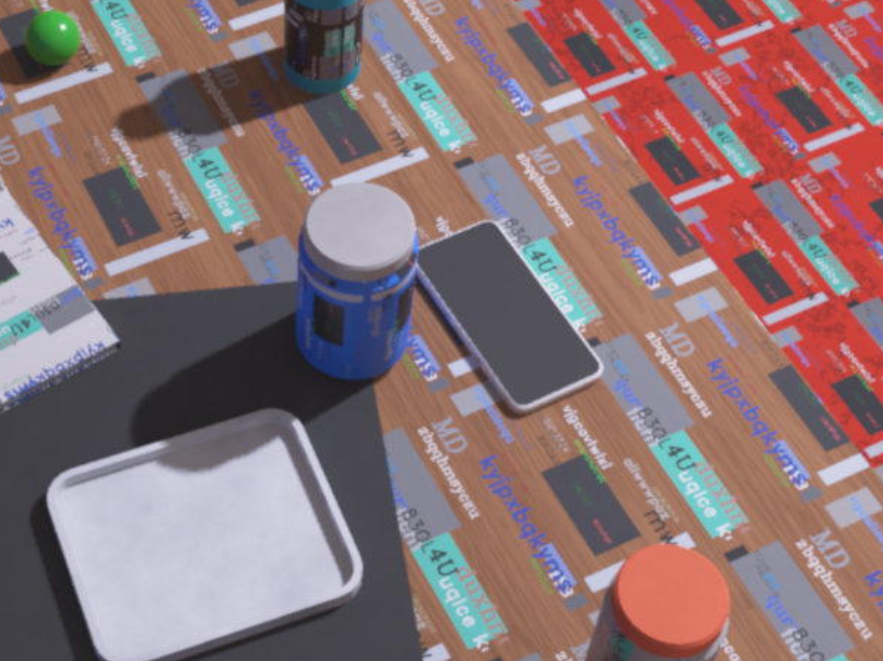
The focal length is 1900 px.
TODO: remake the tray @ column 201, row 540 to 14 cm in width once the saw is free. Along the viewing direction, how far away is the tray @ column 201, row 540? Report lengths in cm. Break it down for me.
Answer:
True span ≈ 16.5 cm
Edges: (73, 581), (331, 495)
Span in pixels = √((331 - 73)² + (581 - 495)²) = 272 px
Depth = focal length · true span / span in pixels = 1900 · 16.5 / 272 = 115.3 cm
